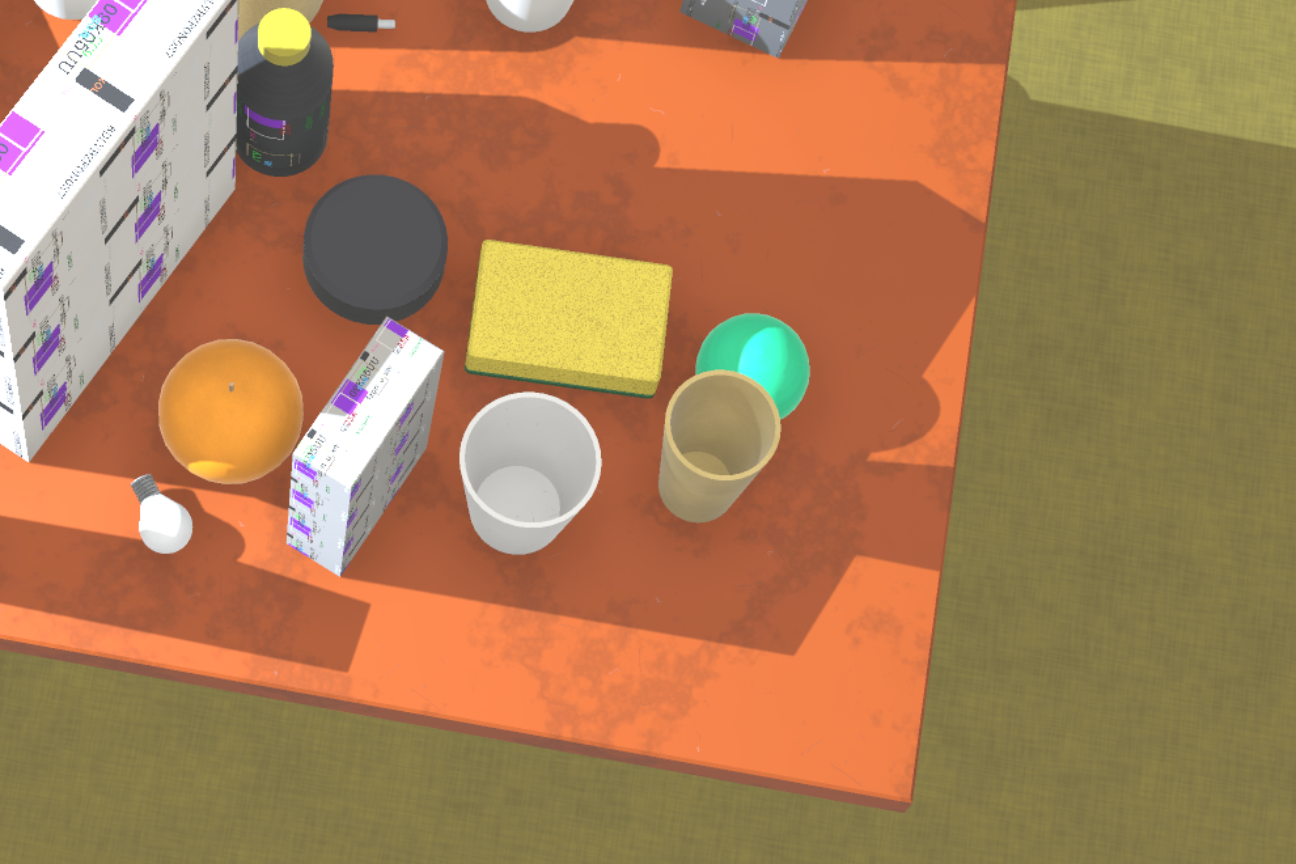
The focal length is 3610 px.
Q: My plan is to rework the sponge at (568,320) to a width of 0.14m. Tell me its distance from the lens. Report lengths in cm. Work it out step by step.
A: Actual span ≈ 7.9 cm
Opposite edges: (560, 385), (578, 253)
Apparent span = √((578 - 560)² + (385 - 253)²) = 133 px
Distance from the camera = focal length × actual span / apparent span = 3610 × 7.9 / 133 = 214.4 cm
